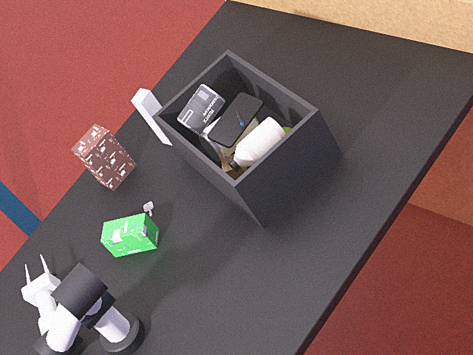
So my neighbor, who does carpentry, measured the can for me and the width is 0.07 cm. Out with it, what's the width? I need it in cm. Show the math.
0.07 cm can't be right, so I'll go by the picture.
Distance from the camera ≈ 221.3 cm
Endpoints: (189, 101), (213, 118)
Size in the image = √((213 − 189)² + (118 − 101)²) = 29 px
Focal length ≈ 900 px
Physical size = distance from the camera × size in the image ÷ focal length = 221.3 × 29 ÷ 900 = 7.1 cm
